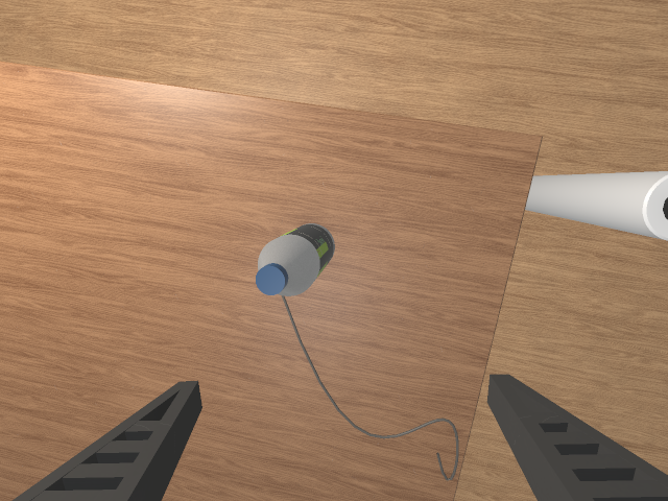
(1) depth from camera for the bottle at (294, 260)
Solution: 0.425 metres
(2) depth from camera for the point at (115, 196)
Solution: 0.632 metres
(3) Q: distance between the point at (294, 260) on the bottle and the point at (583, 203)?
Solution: 0.529 metres
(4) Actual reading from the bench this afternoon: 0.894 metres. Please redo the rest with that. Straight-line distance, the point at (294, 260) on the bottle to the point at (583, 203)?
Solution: 0.894 metres
